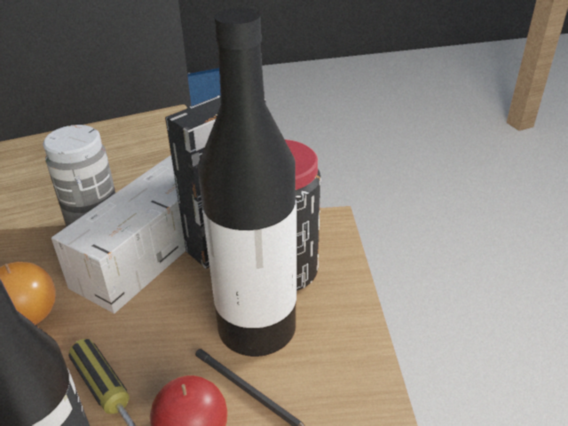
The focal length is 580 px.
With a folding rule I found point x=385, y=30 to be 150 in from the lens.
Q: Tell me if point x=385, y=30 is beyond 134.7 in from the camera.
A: yep
